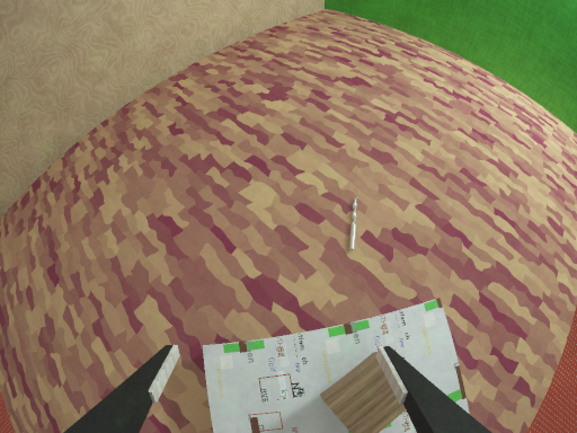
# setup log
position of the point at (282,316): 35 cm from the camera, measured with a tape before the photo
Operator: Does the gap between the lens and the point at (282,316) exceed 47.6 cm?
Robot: No
